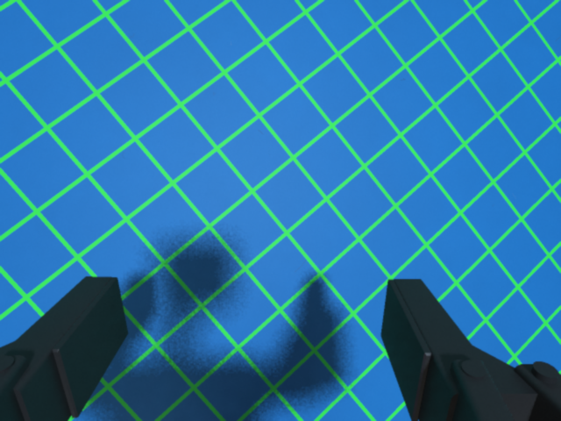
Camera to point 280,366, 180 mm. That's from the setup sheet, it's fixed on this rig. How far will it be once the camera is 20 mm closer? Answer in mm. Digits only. 160
